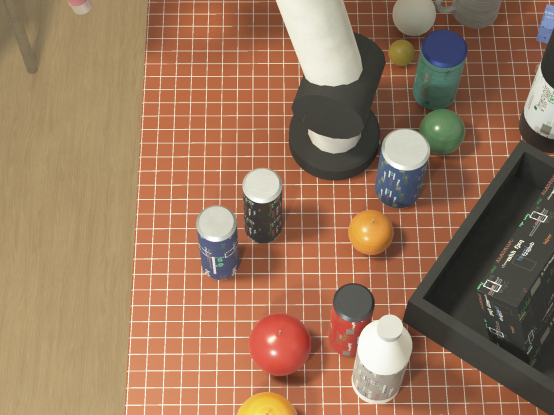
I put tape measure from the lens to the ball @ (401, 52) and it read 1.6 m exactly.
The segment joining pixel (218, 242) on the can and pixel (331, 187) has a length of 0.23 m.
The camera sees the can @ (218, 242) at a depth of 1.37 m.
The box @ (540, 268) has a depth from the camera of 1.31 m.
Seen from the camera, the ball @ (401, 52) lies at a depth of 1.6 m.
